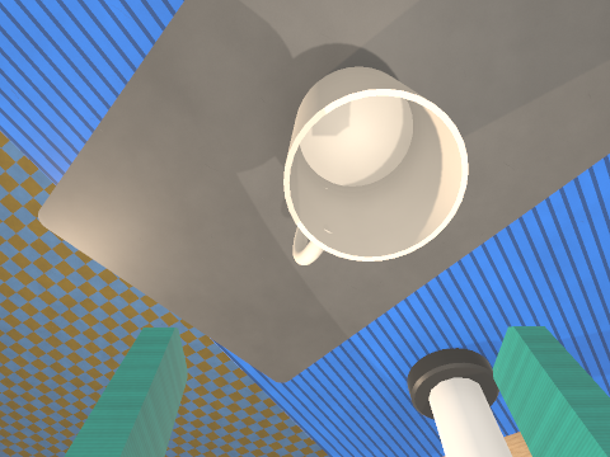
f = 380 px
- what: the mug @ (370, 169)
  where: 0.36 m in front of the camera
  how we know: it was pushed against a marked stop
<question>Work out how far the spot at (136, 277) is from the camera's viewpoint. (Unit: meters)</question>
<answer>Depth: 0.433 m.</answer>
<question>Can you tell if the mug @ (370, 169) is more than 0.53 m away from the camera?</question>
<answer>no</answer>
